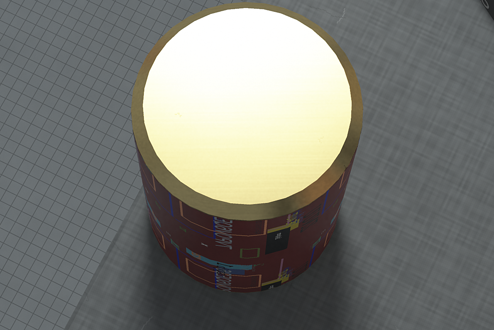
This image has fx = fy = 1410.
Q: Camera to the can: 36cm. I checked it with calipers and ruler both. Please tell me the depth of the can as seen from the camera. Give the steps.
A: Depth = 36.0 cm (as stated)
There's nothing to calculate: the depth is 36.0 cm.
